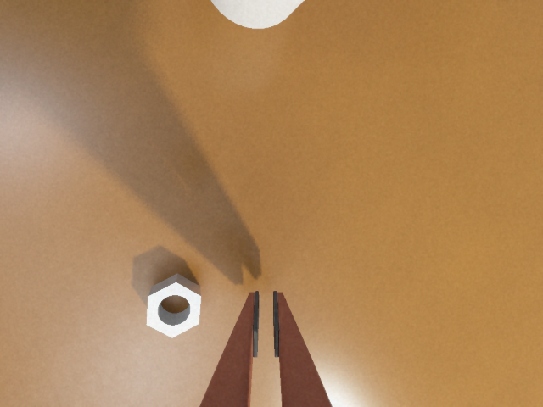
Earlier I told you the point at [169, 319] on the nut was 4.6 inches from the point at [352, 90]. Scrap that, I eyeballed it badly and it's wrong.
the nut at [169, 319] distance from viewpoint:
6.5 inches
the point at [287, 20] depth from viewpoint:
6.6 inches
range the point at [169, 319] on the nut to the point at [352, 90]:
6.4 inches
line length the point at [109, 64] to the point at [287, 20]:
3.7 inches
